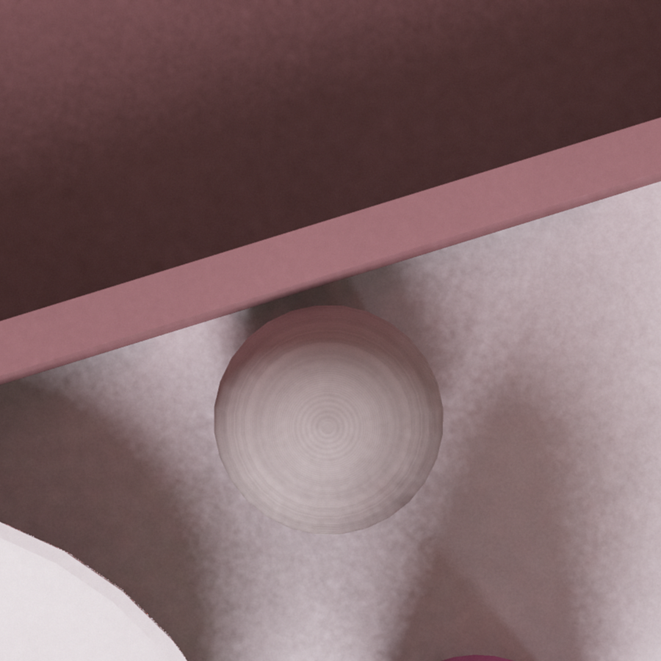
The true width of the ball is 51 mm.
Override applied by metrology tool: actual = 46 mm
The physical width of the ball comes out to 46 mm.
